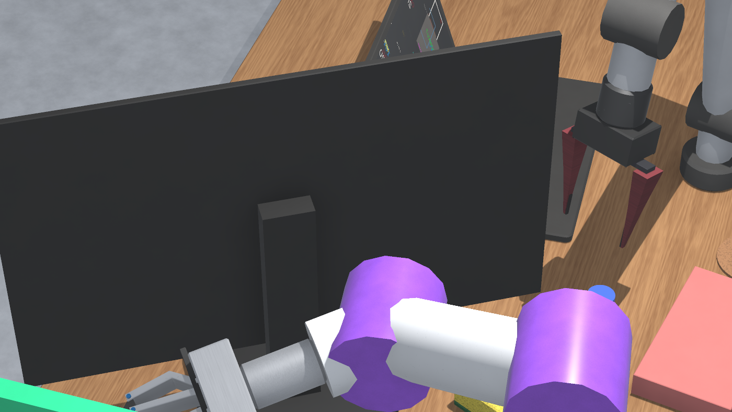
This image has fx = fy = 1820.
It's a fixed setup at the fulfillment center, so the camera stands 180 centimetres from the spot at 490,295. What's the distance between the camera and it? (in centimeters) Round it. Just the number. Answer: 180
